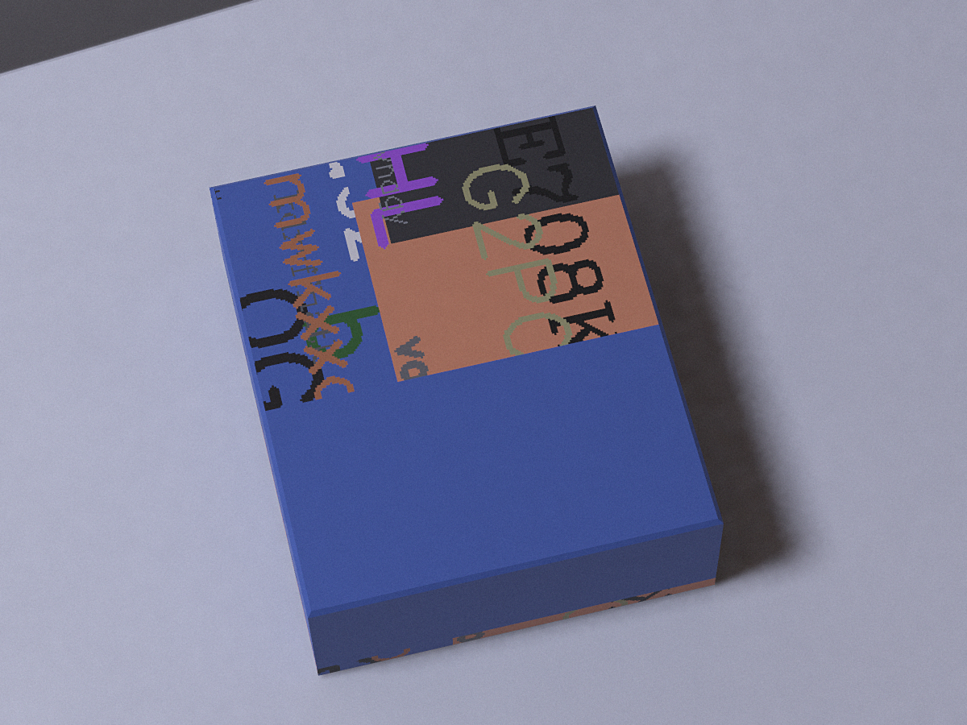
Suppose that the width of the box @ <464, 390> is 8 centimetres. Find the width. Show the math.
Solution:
True size = 8.0 cm (your figure)
No estimate is needed, so the answer is 8.0 cm.
